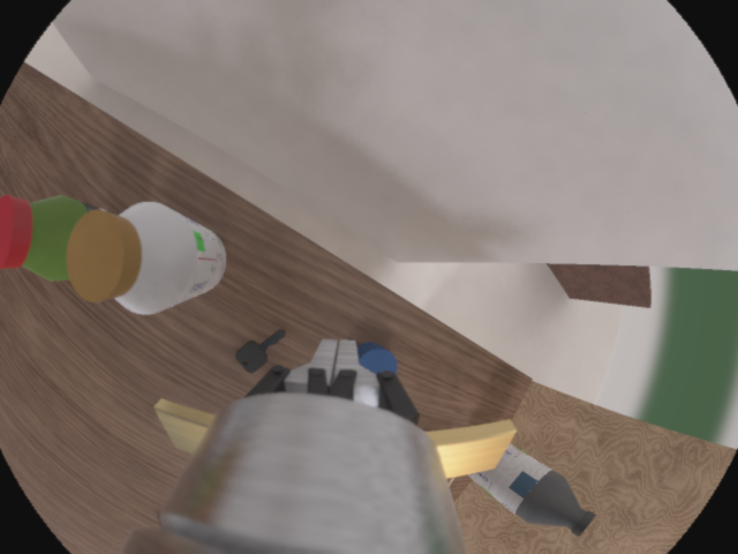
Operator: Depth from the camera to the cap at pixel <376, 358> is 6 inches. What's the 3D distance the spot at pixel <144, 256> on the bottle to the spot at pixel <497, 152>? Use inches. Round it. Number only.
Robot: 11
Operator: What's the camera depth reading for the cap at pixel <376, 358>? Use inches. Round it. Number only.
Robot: 6
